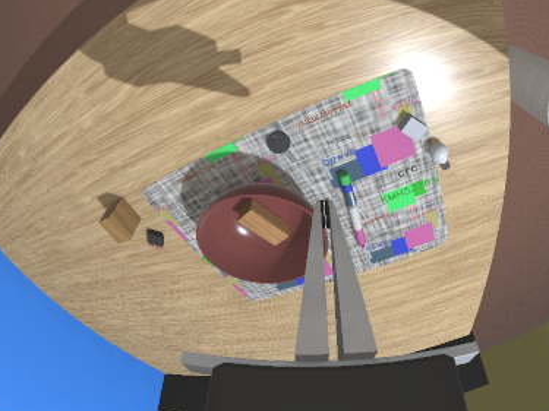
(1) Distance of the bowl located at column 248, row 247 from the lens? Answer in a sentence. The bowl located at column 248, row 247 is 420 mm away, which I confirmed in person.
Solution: It's 420 mm away.
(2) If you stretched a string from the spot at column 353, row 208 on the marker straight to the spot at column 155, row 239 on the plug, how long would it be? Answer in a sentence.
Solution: I get 313 mm.
